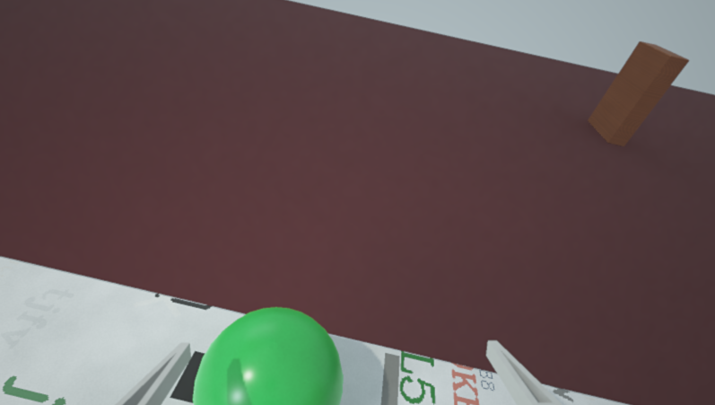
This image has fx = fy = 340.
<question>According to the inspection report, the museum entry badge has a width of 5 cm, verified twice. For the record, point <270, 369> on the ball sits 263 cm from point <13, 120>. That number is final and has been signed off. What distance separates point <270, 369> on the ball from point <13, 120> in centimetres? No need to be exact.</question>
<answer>263 cm</answer>
